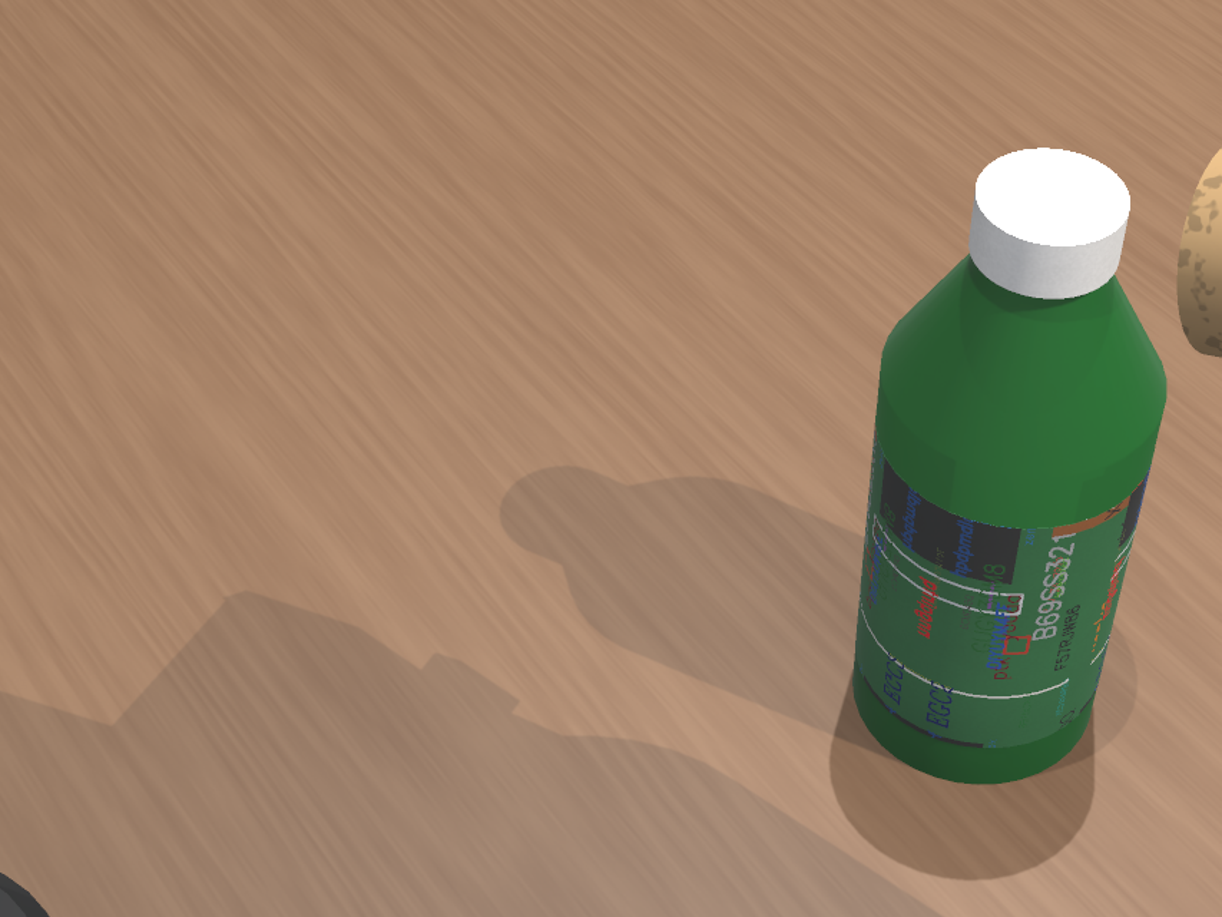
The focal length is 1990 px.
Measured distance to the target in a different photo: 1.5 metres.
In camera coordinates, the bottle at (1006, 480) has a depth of 0.403 metres.
